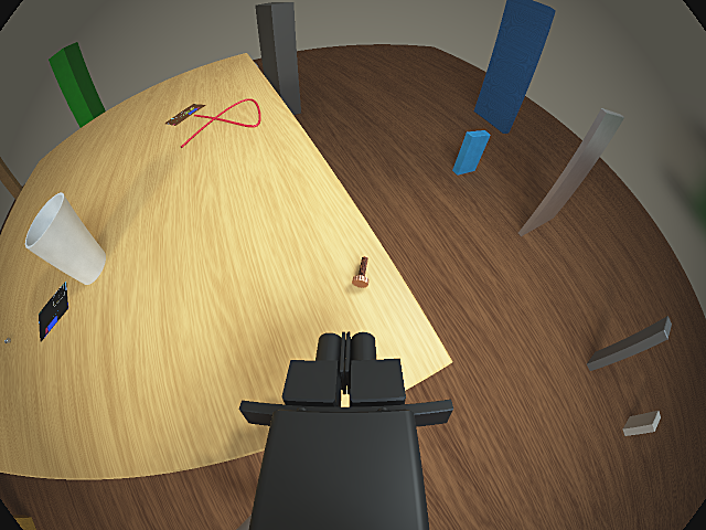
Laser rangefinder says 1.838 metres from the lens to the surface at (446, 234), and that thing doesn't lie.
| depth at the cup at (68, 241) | 0.218 metres |
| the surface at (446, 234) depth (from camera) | 1.838 metres |
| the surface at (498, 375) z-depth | 1.321 metres |
